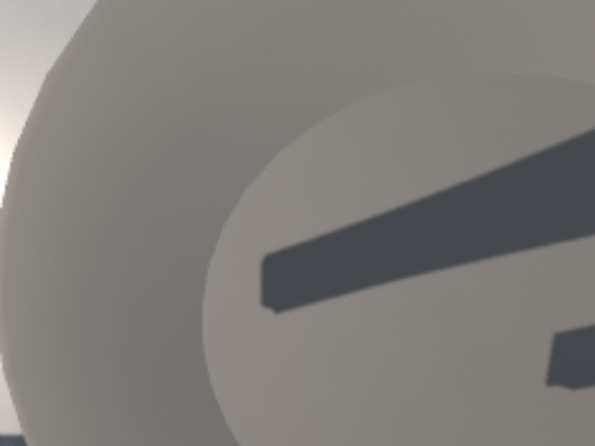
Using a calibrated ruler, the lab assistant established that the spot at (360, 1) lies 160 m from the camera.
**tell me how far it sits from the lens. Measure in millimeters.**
That 160 m doesn't fit this picture. I'd estimate 164 mm.

